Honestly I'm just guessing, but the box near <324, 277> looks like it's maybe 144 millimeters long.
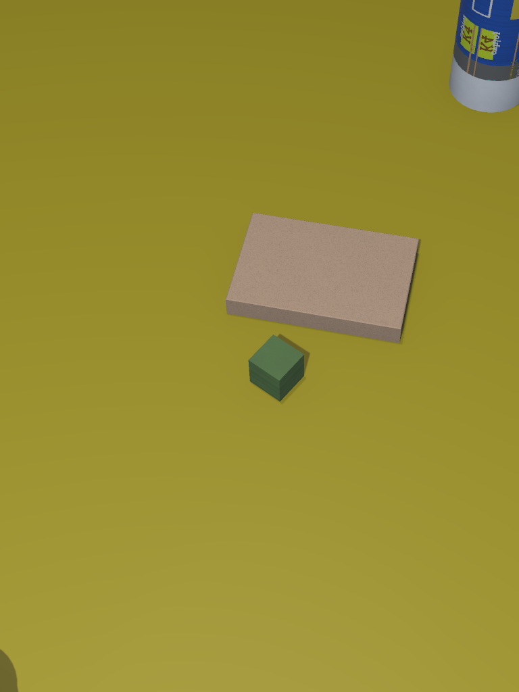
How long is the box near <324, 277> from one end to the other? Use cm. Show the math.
Depth ≈ 94.1 cm
Edges: (237, 261), (409, 290)
Size in the image = √((409 − 237)² + (290 − 261)²) = 174 px
Focal length ≈ 1110 px
Actual size = depth × size in the image / focal length = 94.1 × 174 / 1110 = 14.8 cm
